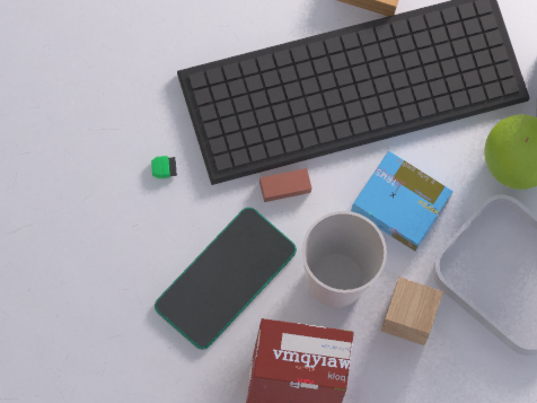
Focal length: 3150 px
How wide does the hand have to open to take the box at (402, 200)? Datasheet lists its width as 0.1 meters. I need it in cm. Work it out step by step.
Actual size = 10.0 cm (as stated)
So the width is 10.0 cm.
